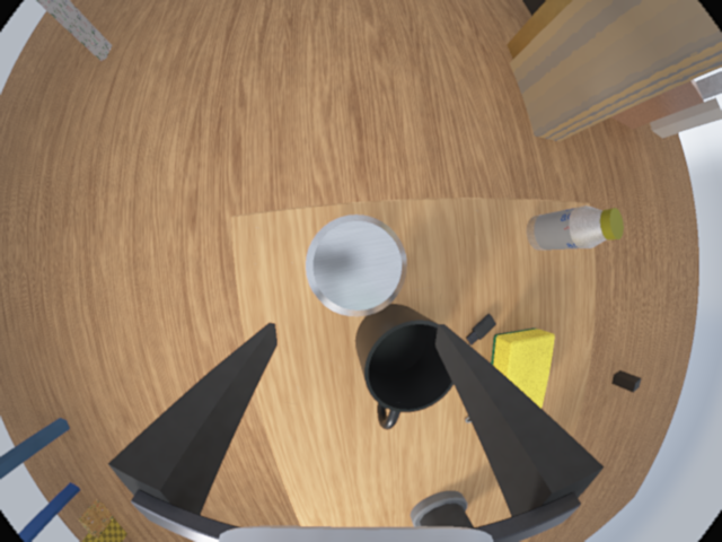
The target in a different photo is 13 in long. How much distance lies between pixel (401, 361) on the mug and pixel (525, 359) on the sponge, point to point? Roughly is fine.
6 in.
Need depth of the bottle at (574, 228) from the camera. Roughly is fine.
8 in.
